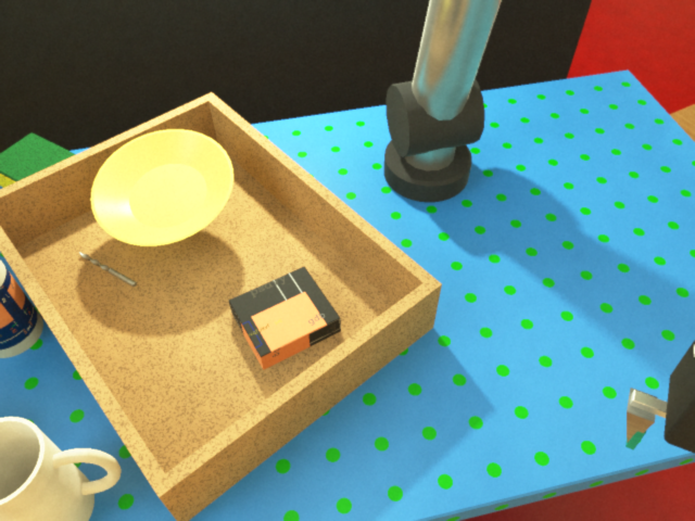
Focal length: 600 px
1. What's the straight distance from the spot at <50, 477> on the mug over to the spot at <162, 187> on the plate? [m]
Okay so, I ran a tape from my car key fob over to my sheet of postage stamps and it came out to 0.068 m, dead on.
0.331
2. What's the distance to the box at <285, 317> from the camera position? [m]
0.594
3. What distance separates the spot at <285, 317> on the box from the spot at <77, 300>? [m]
0.232
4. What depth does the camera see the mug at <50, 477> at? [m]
0.435
